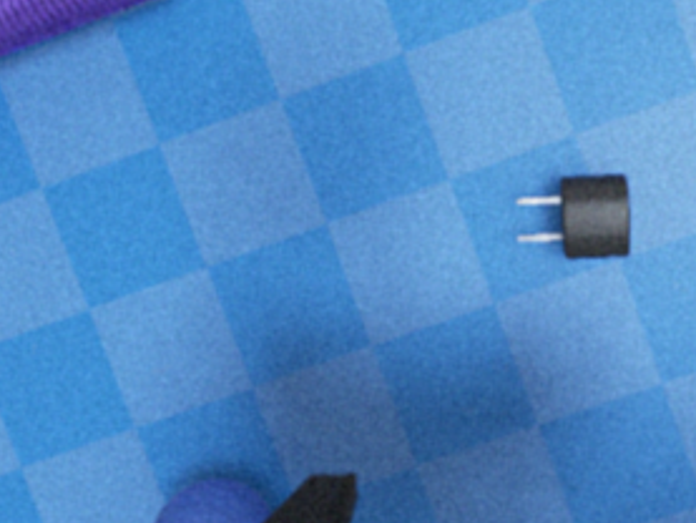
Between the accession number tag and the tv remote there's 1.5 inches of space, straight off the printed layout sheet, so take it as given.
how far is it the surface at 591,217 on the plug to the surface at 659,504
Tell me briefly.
It's about 4.5 inches.
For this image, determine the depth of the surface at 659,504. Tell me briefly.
Roughly 11.8 inches.
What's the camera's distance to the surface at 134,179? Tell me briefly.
It's 13.1 inches away.
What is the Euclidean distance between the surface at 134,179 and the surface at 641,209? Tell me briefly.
It comes to 7.4 inches.
